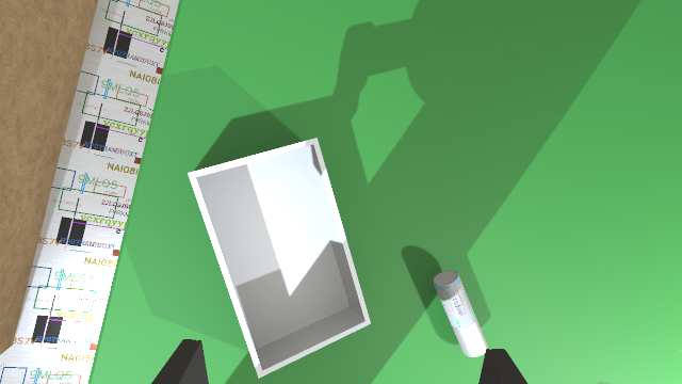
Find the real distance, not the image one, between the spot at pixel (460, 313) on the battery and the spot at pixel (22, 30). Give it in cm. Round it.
Around 69 centimeters
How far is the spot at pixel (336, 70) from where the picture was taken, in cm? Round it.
Around 25 centimeters
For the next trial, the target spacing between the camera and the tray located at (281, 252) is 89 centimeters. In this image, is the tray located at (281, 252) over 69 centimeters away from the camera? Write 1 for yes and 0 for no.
0
